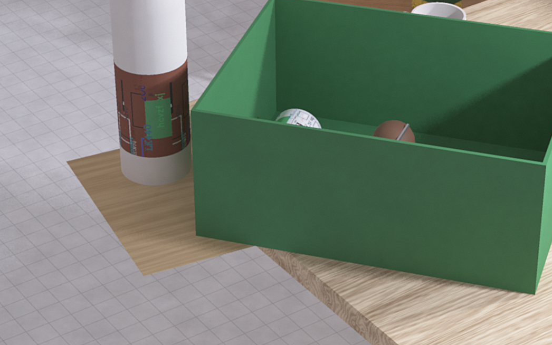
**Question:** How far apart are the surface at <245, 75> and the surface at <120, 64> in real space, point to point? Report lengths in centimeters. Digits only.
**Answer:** 16

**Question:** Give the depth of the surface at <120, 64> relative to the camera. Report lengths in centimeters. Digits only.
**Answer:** 204

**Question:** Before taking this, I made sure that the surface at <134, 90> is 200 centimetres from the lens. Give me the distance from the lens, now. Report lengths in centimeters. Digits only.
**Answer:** 200

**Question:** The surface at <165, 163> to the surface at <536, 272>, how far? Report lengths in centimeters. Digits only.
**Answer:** 47

